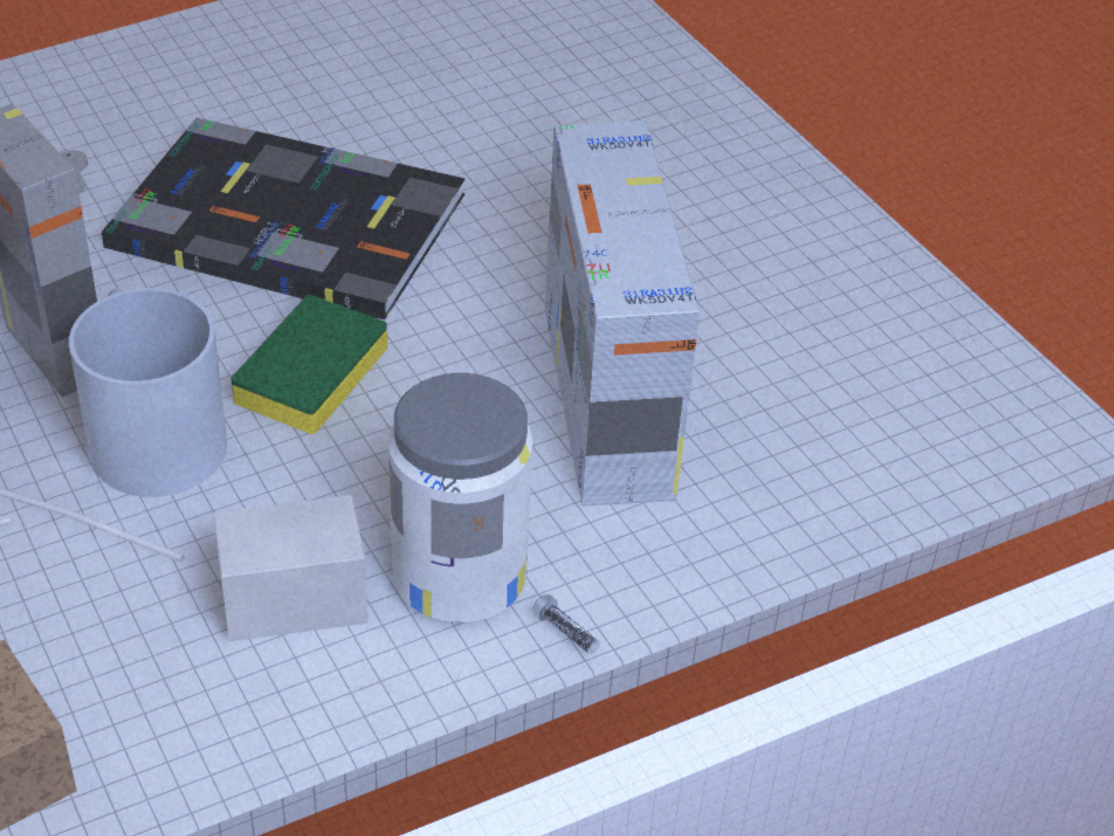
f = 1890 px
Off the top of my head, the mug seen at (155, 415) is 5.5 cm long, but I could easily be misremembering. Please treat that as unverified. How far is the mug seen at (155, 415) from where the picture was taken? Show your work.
True size ~ 13.2 cm
Endpoints: (136, 290), (160, 495)
Size in pixels = sqrt((160 - 136)**2 + (495 - 290)**2) = 206 px
Depth = focal length * true size / size in pixels = 1890 * 13.2 / 206 = 121.1 cm
